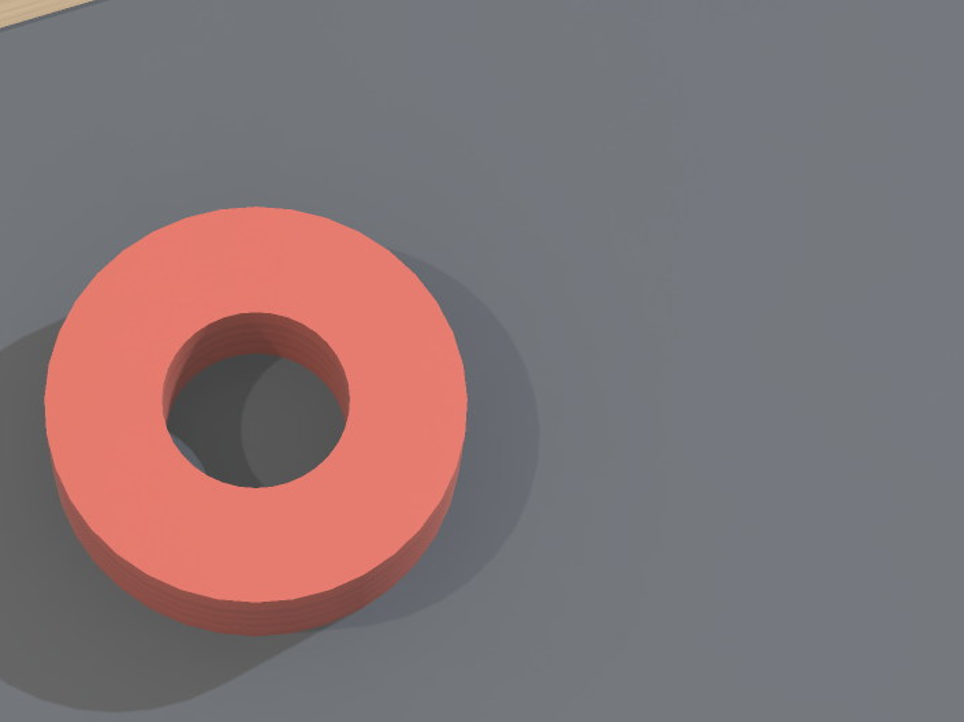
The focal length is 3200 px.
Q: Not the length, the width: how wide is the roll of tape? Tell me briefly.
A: Probably around 7.1 centimeters.
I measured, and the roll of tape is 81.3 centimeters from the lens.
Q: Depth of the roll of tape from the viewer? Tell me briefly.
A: Depth: 81.3 centimeters.
